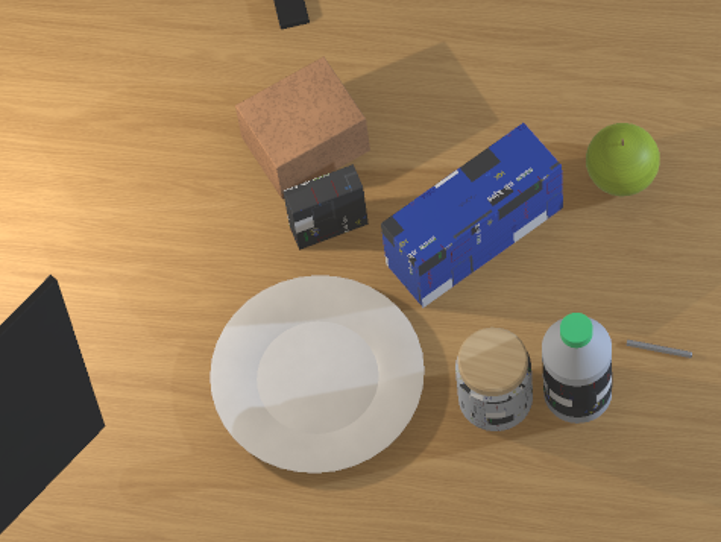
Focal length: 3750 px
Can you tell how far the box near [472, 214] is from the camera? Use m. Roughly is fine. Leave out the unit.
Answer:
3.6
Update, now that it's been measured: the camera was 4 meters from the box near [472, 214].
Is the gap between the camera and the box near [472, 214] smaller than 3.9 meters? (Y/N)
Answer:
N
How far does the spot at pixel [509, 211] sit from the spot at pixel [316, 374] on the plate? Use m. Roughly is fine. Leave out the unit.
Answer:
0.3
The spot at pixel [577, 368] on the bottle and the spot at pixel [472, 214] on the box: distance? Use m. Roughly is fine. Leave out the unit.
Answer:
0.2
